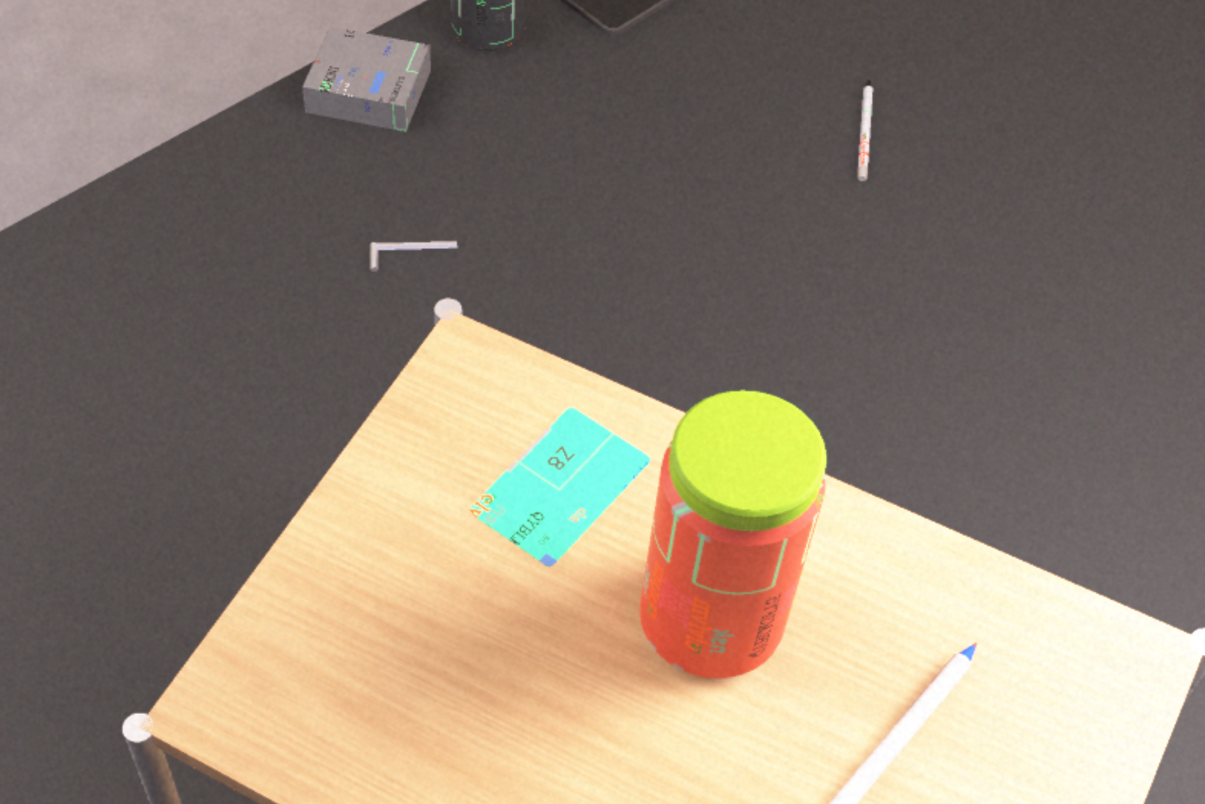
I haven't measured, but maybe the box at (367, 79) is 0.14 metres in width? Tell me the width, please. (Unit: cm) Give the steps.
Distance from the camera ≈ 138.9 cm
Edges: (312, 68), (422, 89)
Span in pixels = √((422 − 312)² + (89 − 68)²) = 112 px
Focal length ≈ 1770 px
Physical span = distance from the camera × span in pixels / focal length = 138.9 × 112 / 1770 = 8.8 cm
